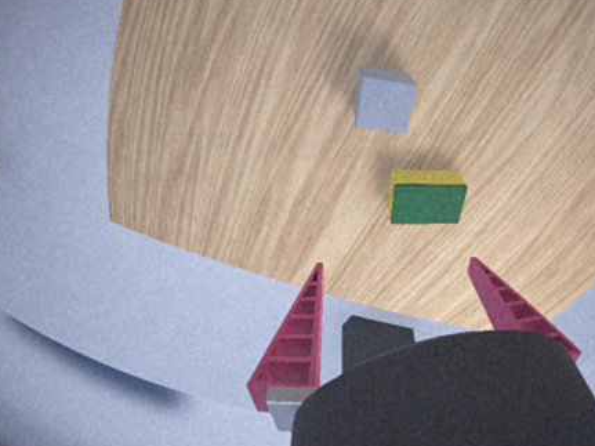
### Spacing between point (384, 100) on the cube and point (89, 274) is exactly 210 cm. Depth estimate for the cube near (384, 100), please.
23.3 cm

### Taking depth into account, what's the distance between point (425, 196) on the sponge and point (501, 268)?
22.3 cm

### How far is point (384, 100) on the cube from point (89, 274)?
210 cm

